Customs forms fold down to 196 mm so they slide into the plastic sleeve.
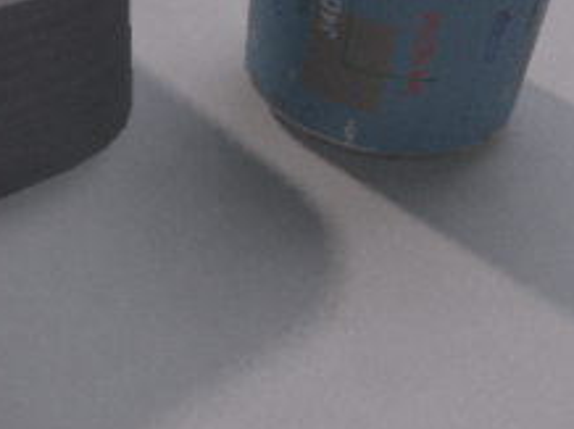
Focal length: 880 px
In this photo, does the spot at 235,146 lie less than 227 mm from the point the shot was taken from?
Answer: Yes.
